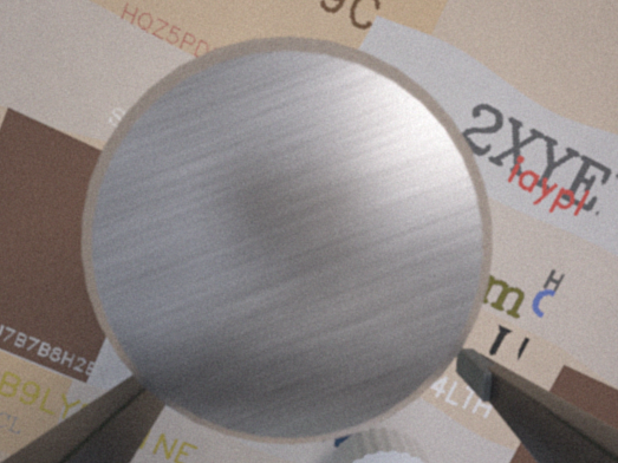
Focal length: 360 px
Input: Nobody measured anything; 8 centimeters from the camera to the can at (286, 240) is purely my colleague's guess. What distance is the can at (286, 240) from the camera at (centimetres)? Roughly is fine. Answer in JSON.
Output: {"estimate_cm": 6}
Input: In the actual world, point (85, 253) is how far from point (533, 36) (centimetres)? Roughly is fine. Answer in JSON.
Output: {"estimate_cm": 20}
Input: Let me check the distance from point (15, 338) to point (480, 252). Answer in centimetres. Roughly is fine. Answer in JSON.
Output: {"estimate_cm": 21}
